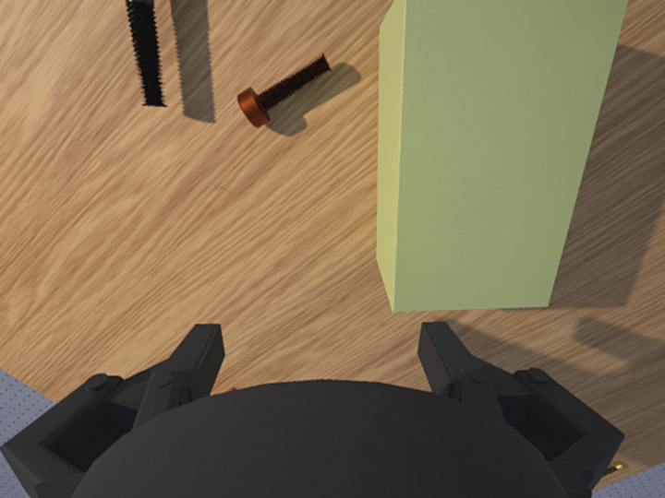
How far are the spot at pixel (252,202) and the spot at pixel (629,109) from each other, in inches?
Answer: ~7 inches
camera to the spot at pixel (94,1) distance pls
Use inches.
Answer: ~5 inches
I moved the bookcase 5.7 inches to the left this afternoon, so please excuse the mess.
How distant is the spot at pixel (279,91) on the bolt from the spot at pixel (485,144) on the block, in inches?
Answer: ~3.3 inches
